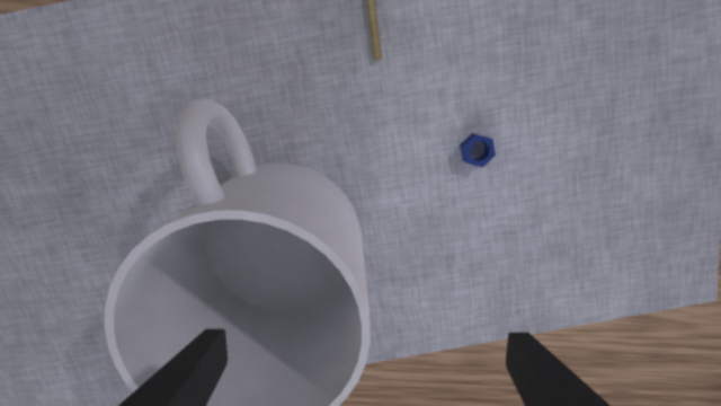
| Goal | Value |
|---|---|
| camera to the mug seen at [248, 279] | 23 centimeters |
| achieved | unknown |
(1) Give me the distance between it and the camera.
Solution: 23.1 centimeters
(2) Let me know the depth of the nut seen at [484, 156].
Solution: 21.5 centimeters
